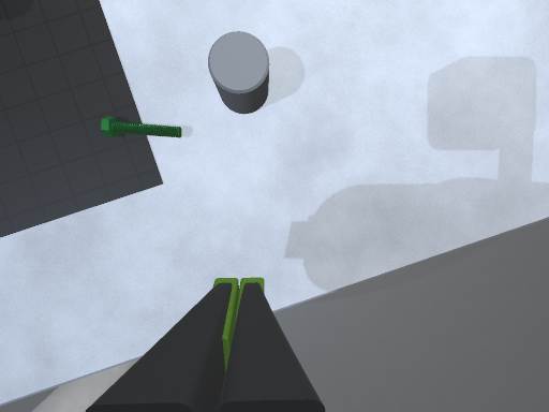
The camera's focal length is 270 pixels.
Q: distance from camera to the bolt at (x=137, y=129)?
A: Roughly 13.8 cm.
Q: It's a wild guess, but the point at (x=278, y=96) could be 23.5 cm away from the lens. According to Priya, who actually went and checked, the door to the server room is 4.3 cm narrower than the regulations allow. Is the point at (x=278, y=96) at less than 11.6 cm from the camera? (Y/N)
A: N
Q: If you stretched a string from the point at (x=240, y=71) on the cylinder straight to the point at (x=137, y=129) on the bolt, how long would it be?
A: They're about 6.3 cm apart.
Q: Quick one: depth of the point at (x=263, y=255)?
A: About 15 cm from the camera.
